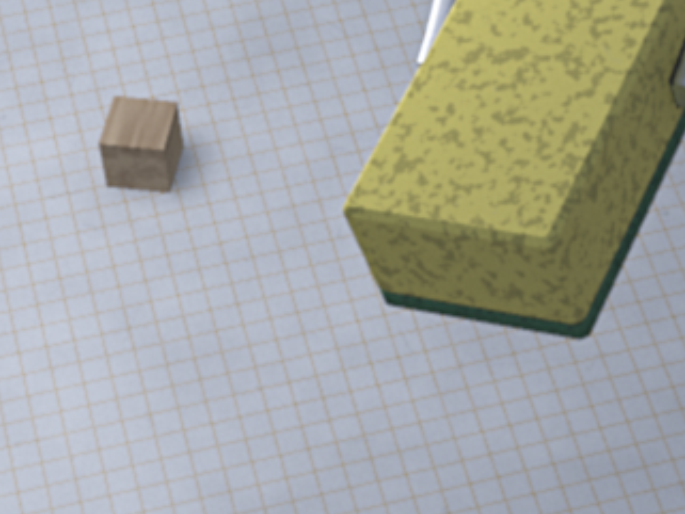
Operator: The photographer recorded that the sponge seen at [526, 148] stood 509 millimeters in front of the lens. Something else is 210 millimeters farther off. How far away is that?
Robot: 719 millimeters
